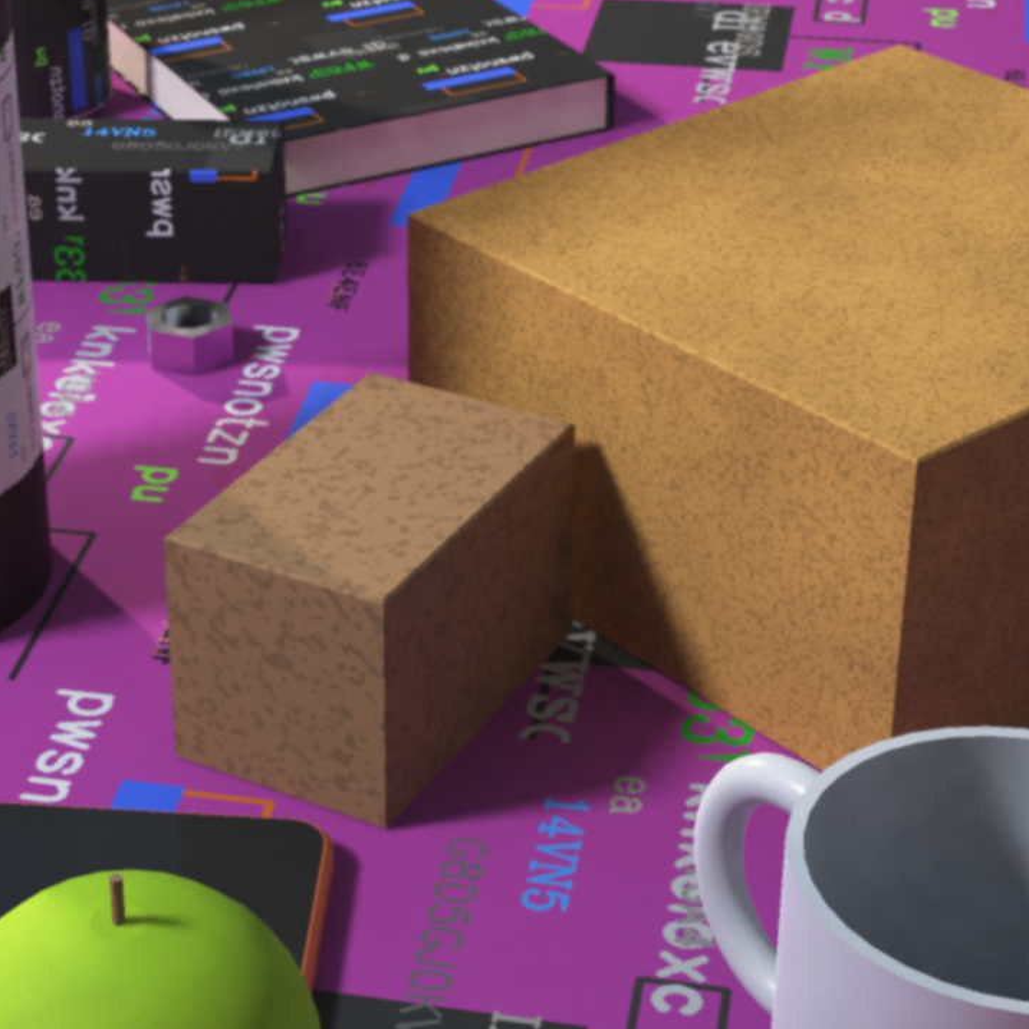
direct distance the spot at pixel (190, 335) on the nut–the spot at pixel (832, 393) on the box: 26.4 centimeters
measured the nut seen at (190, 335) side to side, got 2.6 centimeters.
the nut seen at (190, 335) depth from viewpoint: 85.5 centimeters
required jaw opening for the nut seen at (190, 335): 2.6 centimeters
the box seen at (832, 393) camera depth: 63.6 centimeters
